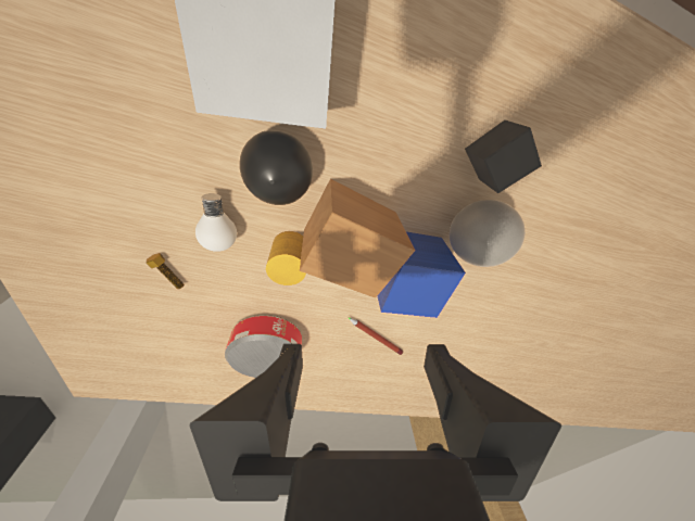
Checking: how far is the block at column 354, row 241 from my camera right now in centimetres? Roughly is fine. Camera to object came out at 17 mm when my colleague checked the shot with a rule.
Roughly 17 cm. The 17 mm figure must have the wrong number or unit.
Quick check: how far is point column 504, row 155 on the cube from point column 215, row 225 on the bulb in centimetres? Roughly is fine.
Straight line: 22 cm.
